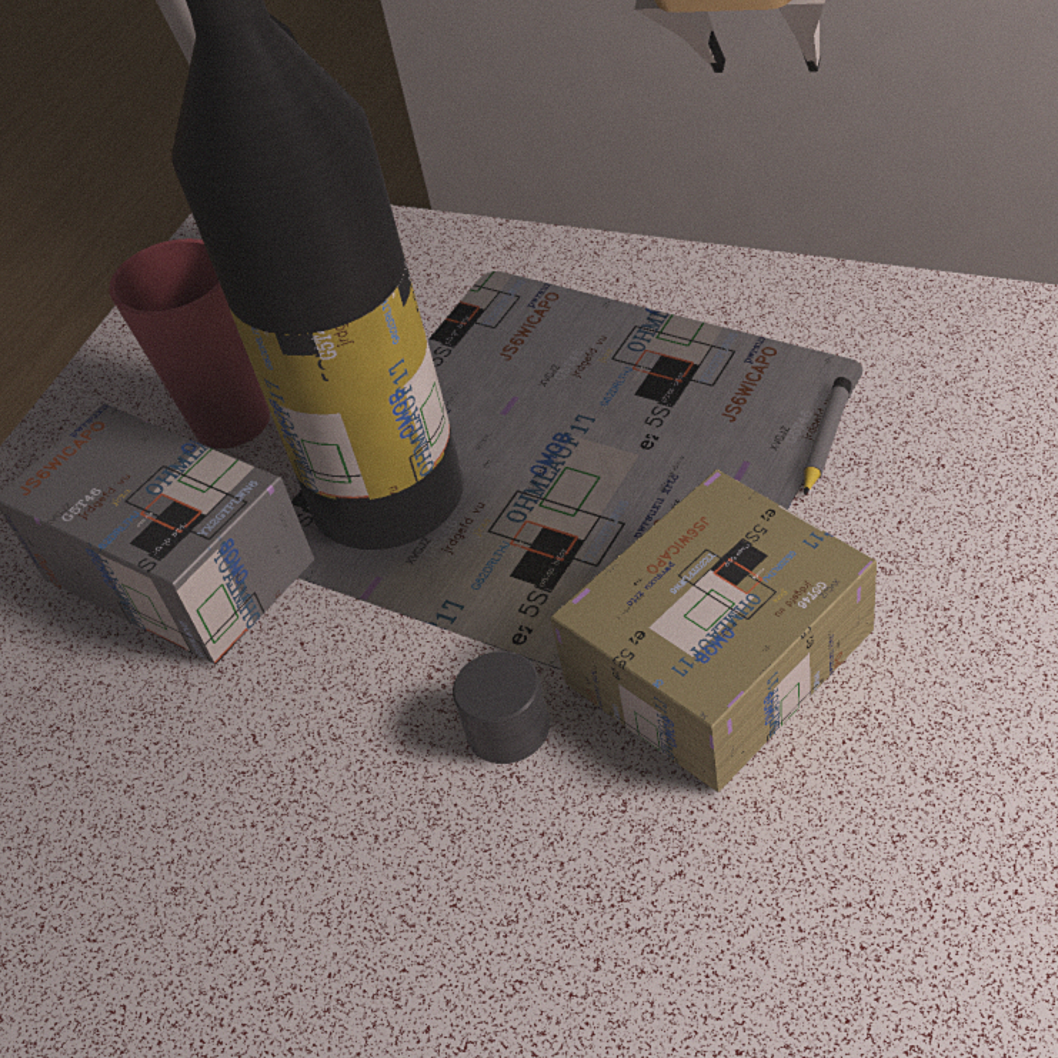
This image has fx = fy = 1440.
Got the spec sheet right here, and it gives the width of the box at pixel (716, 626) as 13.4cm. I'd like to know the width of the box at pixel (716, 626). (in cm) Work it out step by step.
Physical size ≈ 13.4 cm (from the question)
There's nothing to calculate: the width is 13.4 cm.
